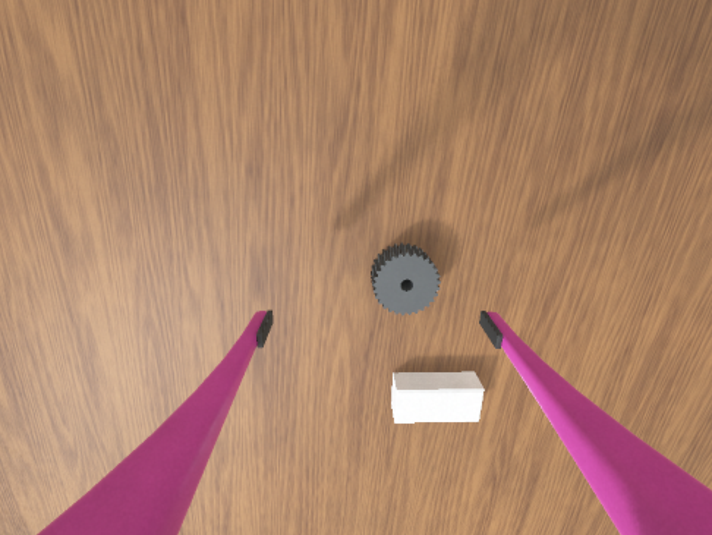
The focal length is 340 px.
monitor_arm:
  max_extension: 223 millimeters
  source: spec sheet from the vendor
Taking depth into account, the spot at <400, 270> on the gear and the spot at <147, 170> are 128 millimeters apart.
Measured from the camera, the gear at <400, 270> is 162 millimeters away.
